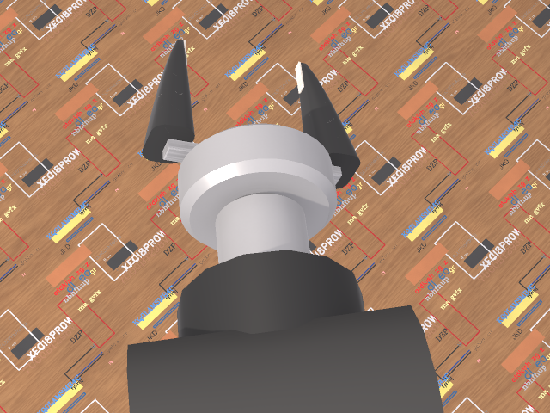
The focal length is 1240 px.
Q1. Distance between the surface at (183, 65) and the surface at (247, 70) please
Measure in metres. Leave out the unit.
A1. 1.094

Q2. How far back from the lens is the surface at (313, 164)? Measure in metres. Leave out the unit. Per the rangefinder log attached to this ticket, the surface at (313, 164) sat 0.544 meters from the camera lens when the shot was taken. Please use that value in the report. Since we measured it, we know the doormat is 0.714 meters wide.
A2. 0.544

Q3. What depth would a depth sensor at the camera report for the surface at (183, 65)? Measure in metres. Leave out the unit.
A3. 0.589

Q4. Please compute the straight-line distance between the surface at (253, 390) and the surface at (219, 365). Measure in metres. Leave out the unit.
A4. 0.017

